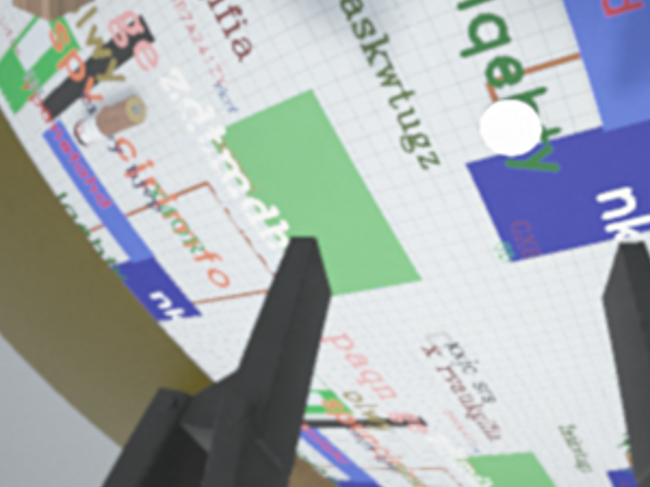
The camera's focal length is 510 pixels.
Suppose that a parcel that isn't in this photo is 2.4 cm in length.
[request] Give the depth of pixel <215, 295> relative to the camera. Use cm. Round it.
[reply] Around 32 cm.
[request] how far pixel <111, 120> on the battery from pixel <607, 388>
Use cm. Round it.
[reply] Around 31 cm.
